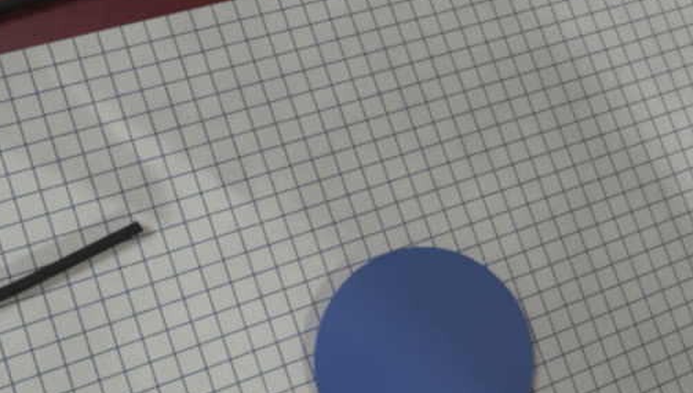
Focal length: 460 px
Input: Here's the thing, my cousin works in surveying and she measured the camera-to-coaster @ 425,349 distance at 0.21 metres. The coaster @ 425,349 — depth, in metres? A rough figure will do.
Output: 0.21
